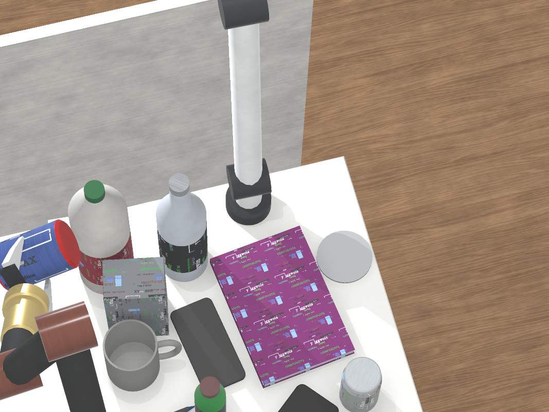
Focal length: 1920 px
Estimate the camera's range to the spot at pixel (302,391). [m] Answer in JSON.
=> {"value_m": 2.97}
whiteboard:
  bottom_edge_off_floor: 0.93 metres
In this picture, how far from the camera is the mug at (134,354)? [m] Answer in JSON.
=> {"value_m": 2.99}
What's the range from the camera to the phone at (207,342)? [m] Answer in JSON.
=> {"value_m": 3}
